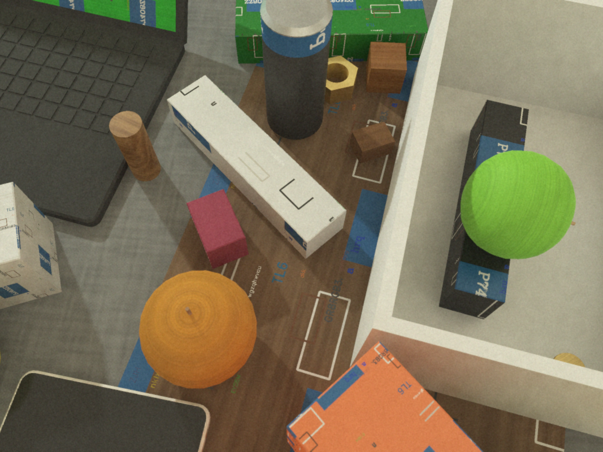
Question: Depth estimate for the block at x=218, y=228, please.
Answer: 40.3 cm

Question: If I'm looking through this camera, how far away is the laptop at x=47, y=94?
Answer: 48.8 cm

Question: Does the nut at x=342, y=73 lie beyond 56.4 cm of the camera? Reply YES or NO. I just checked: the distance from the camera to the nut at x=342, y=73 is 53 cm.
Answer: NO

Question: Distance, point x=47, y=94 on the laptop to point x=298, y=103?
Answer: 25.6 cm

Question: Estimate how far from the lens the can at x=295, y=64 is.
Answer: 40.7 cm

